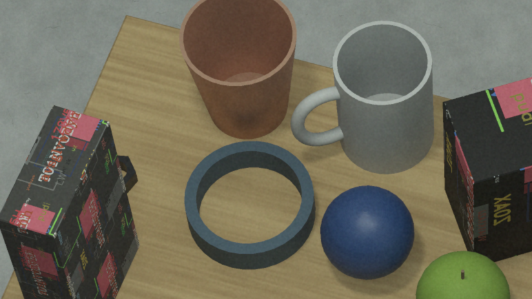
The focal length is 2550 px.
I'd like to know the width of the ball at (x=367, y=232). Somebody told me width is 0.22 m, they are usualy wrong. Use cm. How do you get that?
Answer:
Distance from the camera ≈ 178.2 cm
Opposite edges: (320, 232), (414, 232)
Size in the image = 414 - 320 = 94 px
True size = distance from the camera · size in the image / focal length = 178.2 · 94 / 2550 = 6.6 cm
